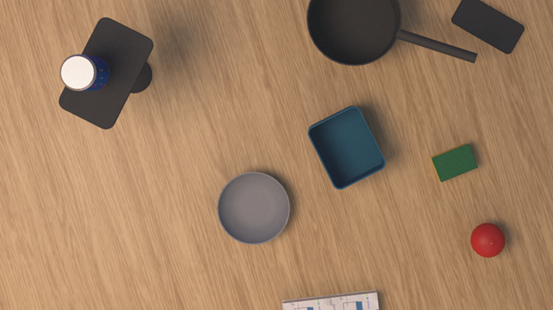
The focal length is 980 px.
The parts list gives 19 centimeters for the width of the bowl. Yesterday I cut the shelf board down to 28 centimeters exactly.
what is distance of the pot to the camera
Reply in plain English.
That's 260 centimeters.
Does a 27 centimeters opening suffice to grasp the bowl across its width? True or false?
True
